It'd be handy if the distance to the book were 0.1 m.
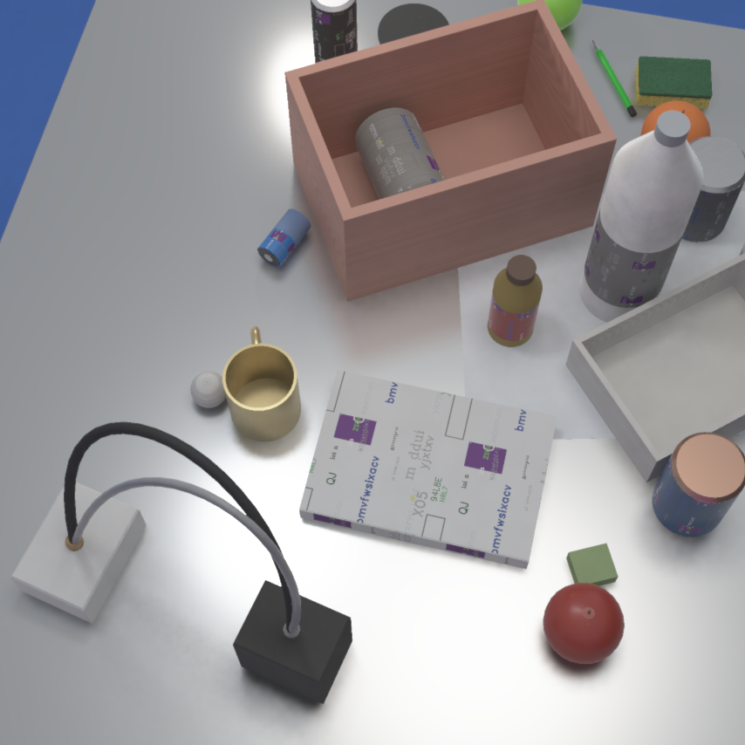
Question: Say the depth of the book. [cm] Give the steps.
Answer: Real span ~ 16.9 cm
Edge pixels: (412, 542), (445, 392)
Span in the image = sqrt((445 - 412)**2 + (542 - 392)**2) = 154 px
Focal length ~ 1330 px
Depth = focal length * real span / span in the image = 1330 * 16.9 / 154 = 146.0 cm
